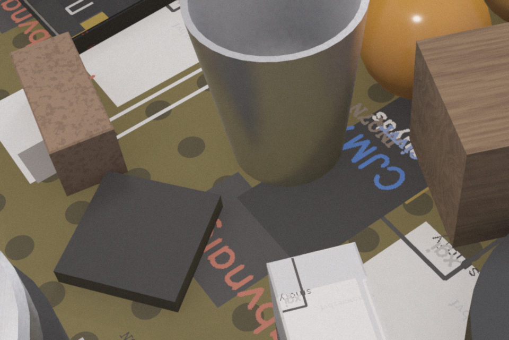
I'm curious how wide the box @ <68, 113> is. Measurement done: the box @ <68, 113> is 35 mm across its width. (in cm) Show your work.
Actual size = 3.5 cm, as given
So the width is 3.5 cm.
